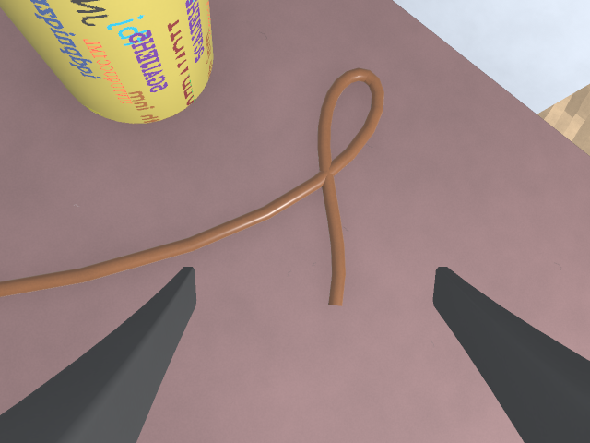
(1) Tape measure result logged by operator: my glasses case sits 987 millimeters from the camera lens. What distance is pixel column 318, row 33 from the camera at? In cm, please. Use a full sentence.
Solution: The distance from the camera to pixel column 318, row 33 is 22.6 cm.
